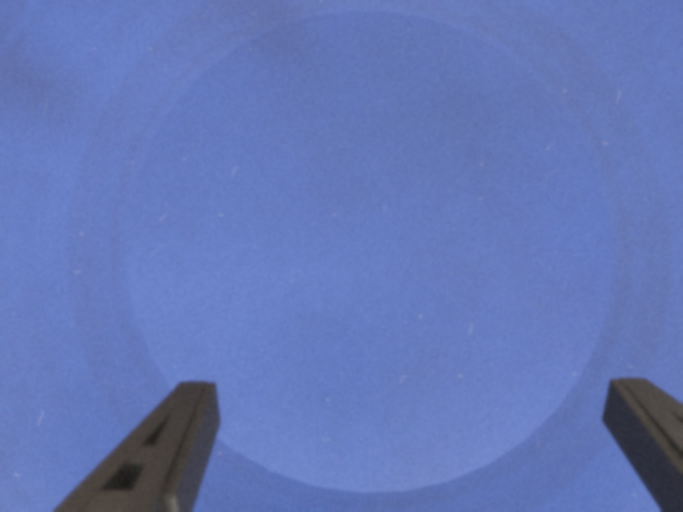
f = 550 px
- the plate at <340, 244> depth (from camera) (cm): 15.6
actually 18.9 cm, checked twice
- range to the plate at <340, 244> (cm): 18.9
